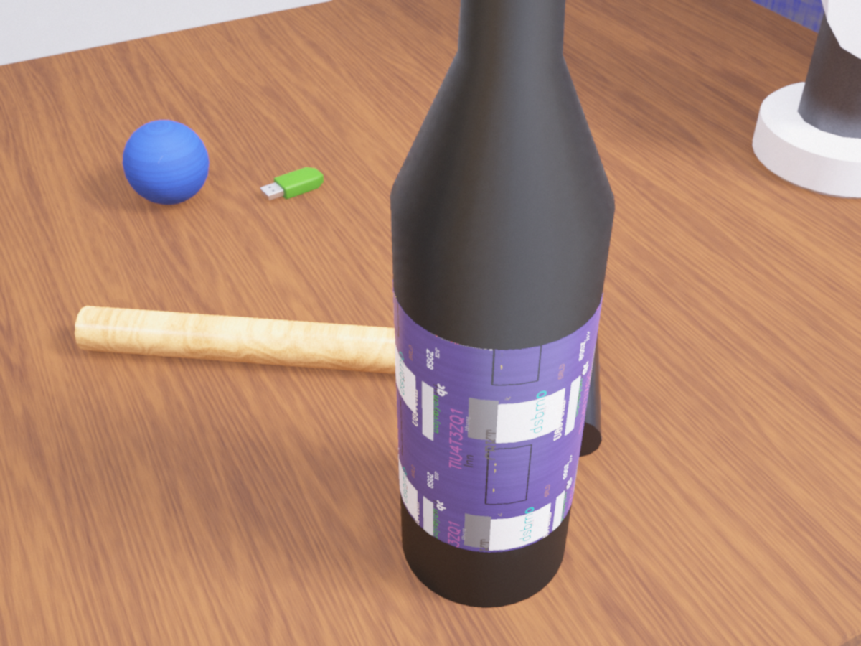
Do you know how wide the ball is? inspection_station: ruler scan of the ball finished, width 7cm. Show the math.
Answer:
True size ≈ 7.0 cm (from the question)
There's nothing to calculate: the width is 7.0 cm.
